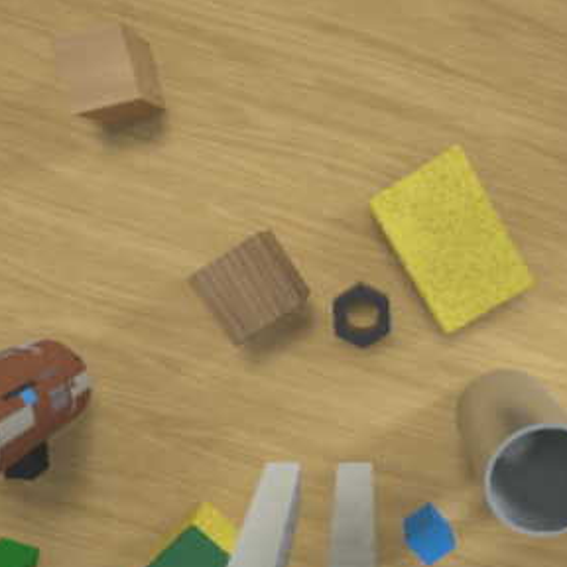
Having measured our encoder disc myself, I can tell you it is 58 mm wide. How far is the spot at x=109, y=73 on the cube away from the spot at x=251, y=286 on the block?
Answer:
~146 mm.
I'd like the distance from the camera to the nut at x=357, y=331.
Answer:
~354 mm.
